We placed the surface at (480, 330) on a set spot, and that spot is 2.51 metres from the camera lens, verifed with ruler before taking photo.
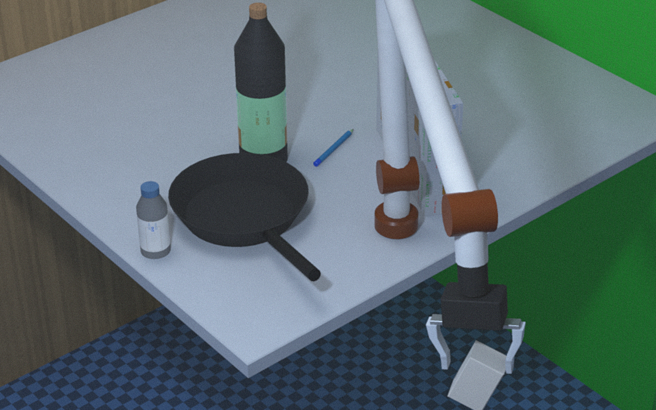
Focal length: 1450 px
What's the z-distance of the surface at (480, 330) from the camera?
2.51 metres
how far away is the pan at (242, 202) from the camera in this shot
1.82 metres
